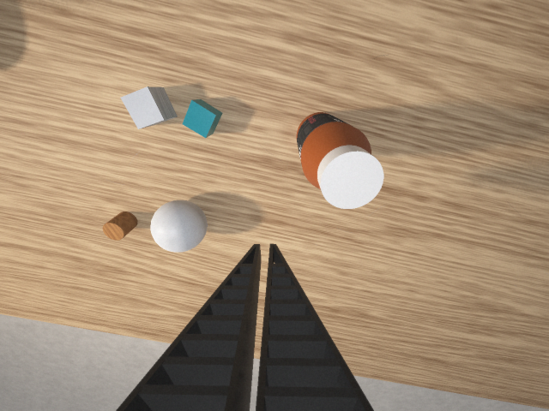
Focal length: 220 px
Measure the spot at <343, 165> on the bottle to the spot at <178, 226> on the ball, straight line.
Straight-line distance, the spot at <343, 165> on the bottle to the spot at <178, 226> on the ball: 17.2cm.

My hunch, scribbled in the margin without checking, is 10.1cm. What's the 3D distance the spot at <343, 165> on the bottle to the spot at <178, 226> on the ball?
In the real scene, the spot at <343, 165> on the bottle and the spot at <178, 226> on the ball are separated by 17.2cm, point to point.

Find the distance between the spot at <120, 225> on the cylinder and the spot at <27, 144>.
The Euclidean distance from the spot at <120, 225> on the cylinder to the spot at <27, 144> measures 12.8cm.

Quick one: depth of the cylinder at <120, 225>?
The depth of the cylinder at <120, 225> is 24.9cm.

